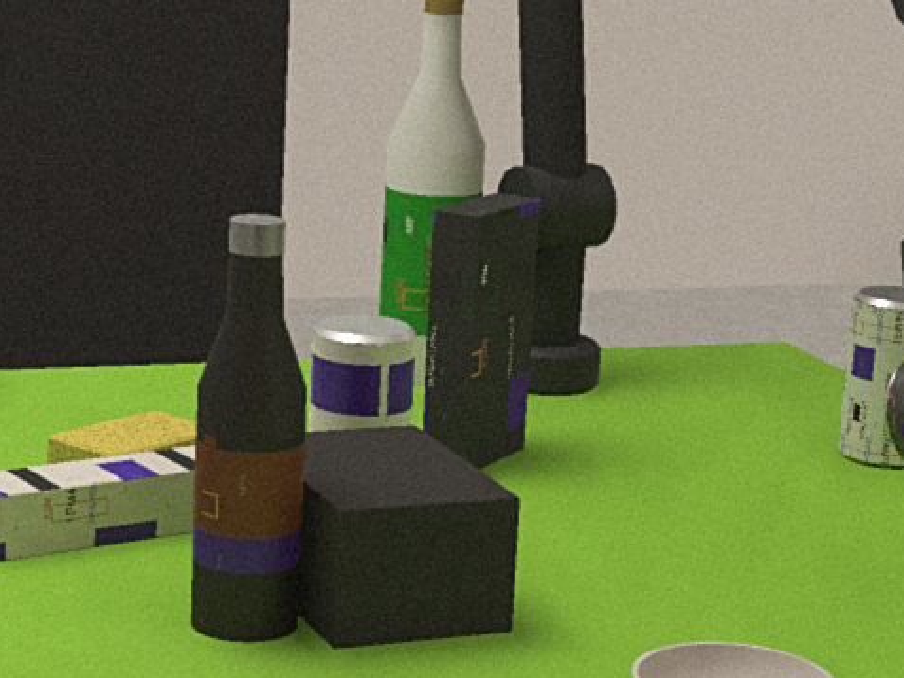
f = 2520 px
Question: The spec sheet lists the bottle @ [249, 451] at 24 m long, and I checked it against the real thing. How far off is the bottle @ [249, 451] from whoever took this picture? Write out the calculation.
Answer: 24 m can't be right, so I'll go by the picture.
Actual size ≈ 23.5 cm
Opposite edges: (242, 641), (258, 215)
Apparent size = √((258 − 242)² + (641 − 215)²) = 426 px
Distance = focal length × actual size / apparent size = 2520 × 23.5 / 426 = 139.0 cm
